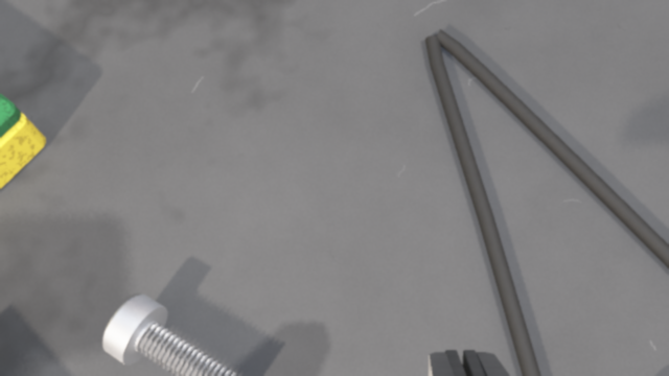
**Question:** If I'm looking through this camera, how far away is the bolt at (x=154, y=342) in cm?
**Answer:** 18.1cm

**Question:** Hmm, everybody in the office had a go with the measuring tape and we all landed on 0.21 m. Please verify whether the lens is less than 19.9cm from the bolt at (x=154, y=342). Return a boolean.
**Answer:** false

